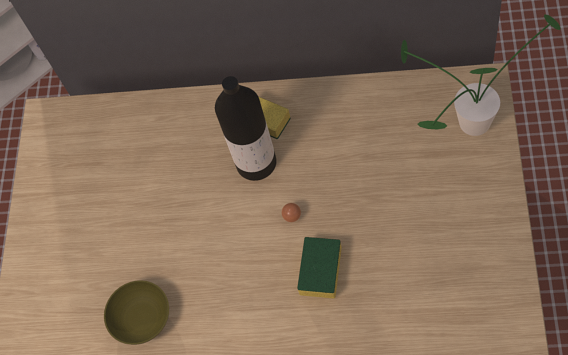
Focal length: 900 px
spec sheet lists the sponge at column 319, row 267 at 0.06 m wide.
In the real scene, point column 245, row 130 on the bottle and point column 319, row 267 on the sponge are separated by 0.24 m, point to point.
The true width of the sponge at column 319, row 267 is 0.06 m.
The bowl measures 0.1 m across.
